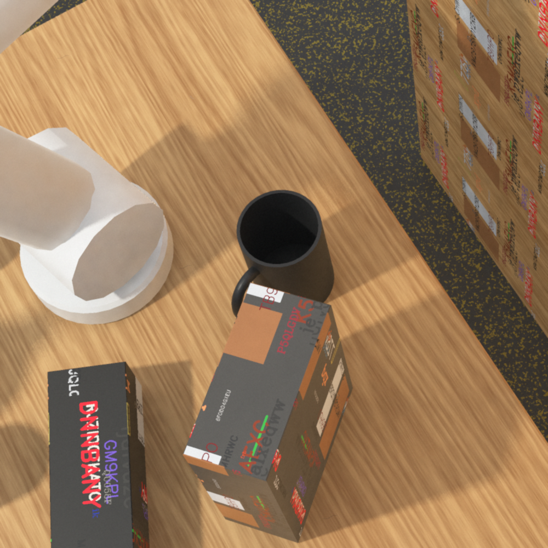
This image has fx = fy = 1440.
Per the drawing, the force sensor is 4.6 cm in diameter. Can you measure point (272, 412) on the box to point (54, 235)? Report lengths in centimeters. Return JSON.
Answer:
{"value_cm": 26}
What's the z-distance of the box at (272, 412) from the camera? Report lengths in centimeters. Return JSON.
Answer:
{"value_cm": 108}
